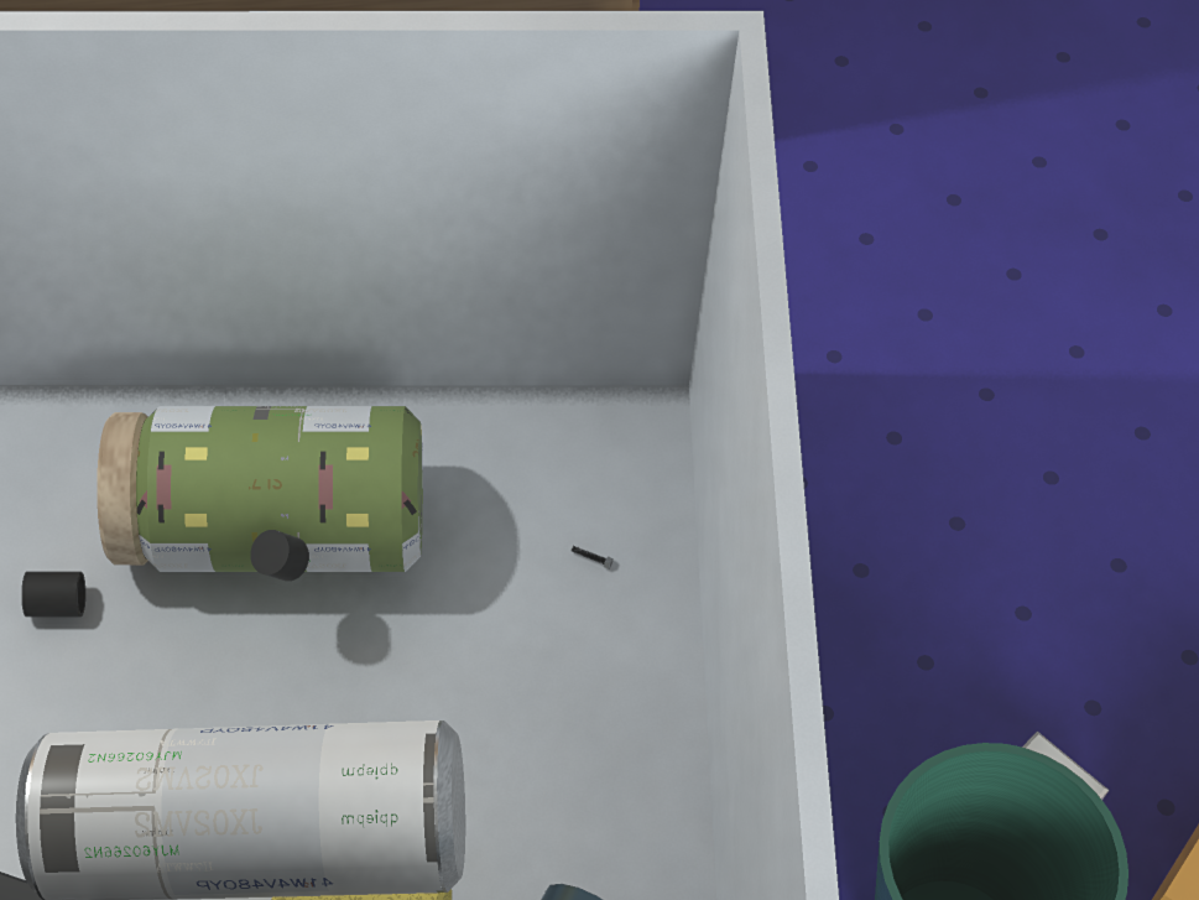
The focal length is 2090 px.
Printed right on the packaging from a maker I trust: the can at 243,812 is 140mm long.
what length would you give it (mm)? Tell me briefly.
Based on your figure, 140mm.

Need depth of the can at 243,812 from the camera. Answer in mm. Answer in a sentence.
The depth is 647mm.

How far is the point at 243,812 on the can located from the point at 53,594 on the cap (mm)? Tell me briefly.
229mm

